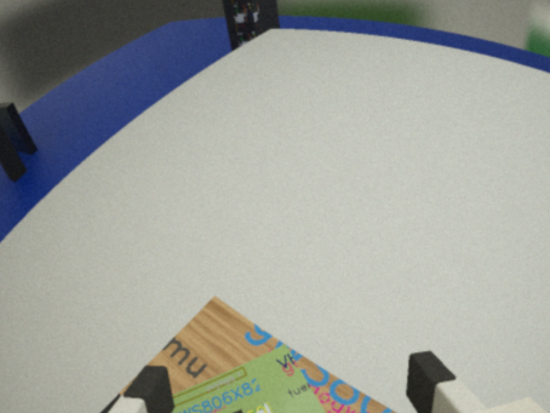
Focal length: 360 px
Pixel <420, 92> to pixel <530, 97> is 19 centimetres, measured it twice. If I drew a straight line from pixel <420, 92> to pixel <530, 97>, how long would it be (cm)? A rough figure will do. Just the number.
19

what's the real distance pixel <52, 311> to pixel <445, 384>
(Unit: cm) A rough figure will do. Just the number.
30

